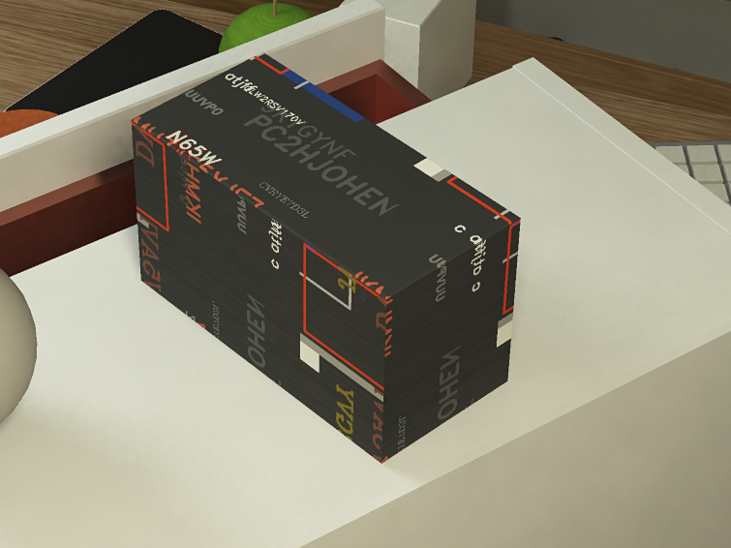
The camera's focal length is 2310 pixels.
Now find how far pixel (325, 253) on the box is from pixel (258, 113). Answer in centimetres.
Approx. 7.8 centimetres
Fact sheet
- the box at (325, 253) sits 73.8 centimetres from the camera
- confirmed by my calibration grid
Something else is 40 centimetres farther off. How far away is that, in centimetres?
113.8 centimetres
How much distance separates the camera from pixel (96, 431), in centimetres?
Approx. 78 centimetres
